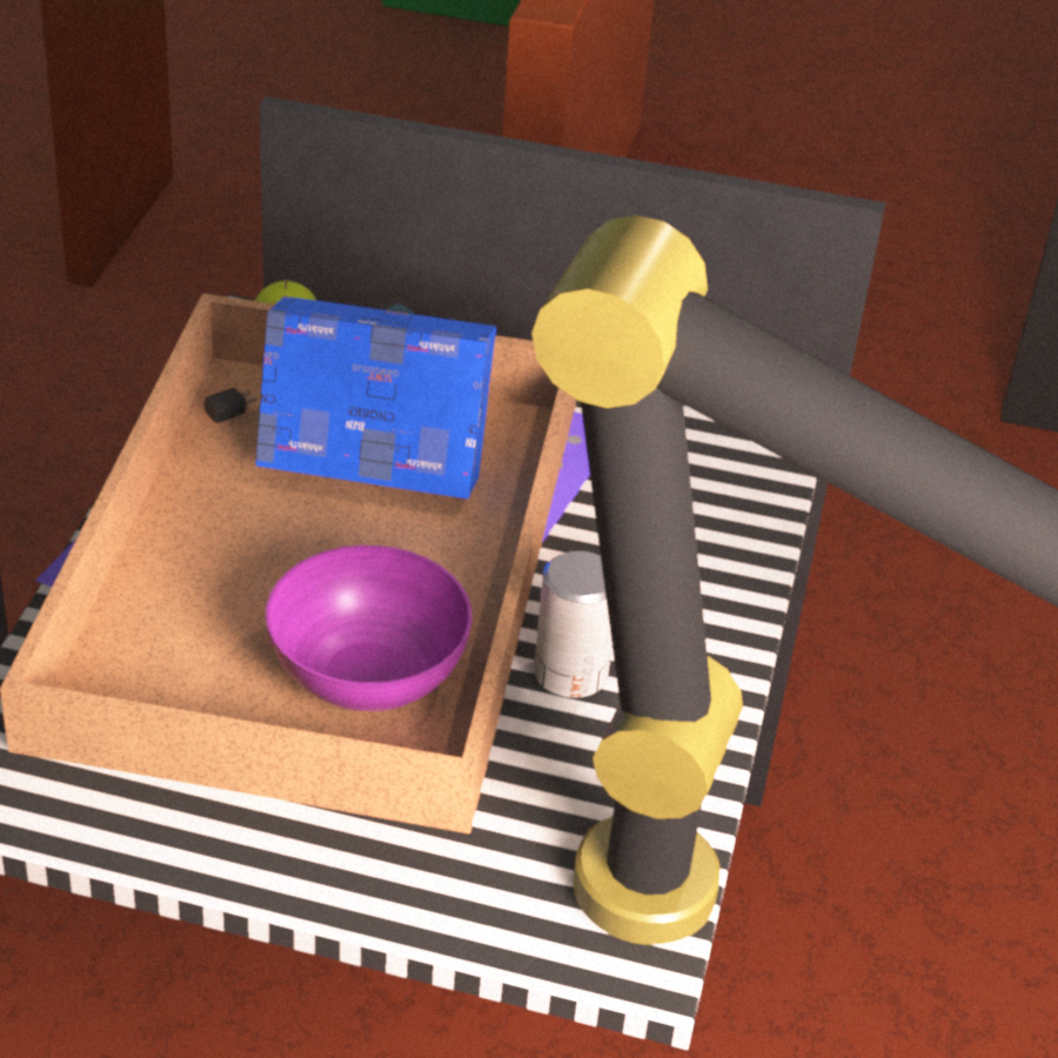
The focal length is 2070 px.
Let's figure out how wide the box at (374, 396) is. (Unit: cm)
22 cm
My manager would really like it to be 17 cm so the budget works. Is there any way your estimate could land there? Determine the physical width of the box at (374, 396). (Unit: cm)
22 cm
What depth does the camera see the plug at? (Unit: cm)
210 cm
